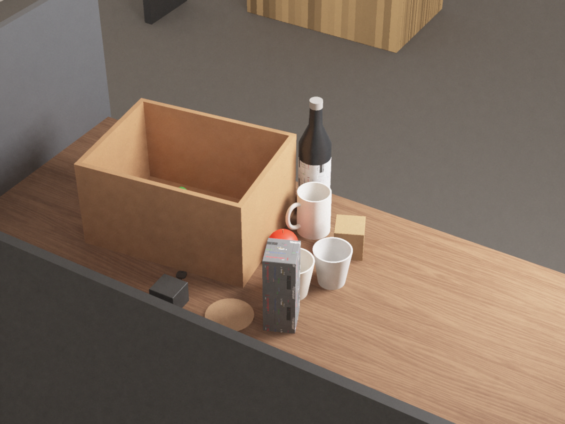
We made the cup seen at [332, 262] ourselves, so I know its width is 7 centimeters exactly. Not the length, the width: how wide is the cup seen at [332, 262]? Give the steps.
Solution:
True size: about 7.0 cm (from the question)
Answer: 7.0 cm
